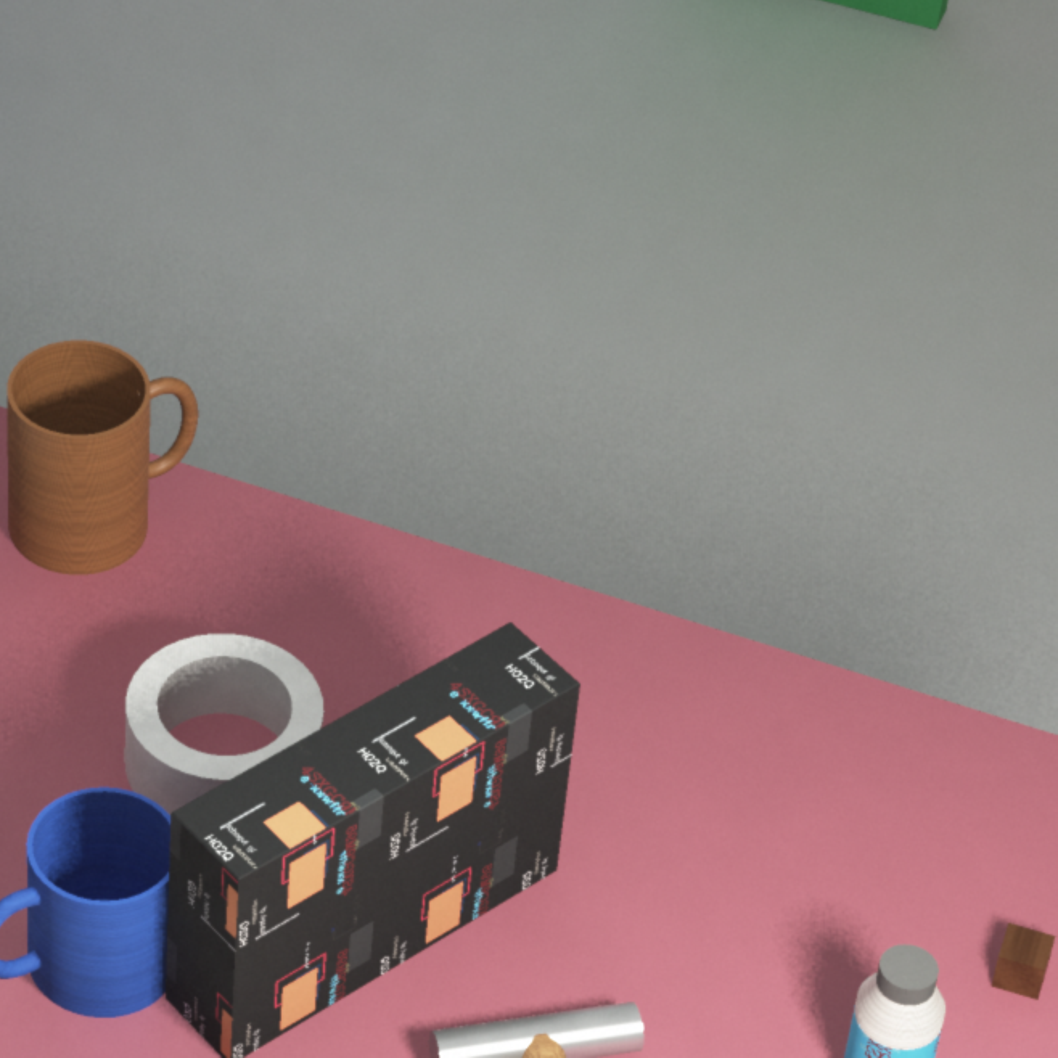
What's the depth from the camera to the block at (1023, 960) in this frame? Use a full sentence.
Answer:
Relative to the camera, the block at (1023, 960) sits at a depth of 7.5 feet.
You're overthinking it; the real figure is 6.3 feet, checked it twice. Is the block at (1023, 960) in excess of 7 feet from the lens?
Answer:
no
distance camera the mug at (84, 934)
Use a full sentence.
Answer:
Seen from the camera, the mug at (84, 934) lies at a depth of 6.2 feet.
